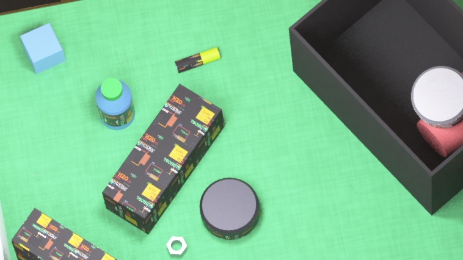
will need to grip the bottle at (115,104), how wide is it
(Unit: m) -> 0.05
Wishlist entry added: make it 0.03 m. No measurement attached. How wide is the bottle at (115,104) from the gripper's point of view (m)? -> 0.05
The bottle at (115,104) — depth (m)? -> 5.23
